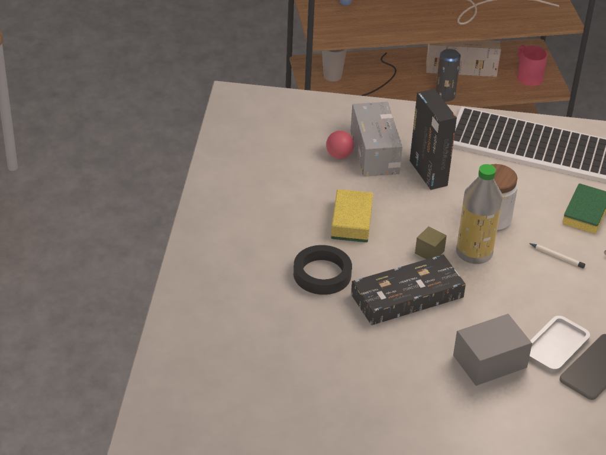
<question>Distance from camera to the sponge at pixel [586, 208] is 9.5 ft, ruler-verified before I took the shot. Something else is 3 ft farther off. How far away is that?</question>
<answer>12.5 ft.</answer>
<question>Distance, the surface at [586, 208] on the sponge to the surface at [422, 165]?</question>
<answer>About 1.1 ft.</answer>
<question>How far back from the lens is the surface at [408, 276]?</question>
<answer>About 8.9 ft.</answer>
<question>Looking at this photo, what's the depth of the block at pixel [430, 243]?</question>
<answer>About 9.1 ft.</answer>
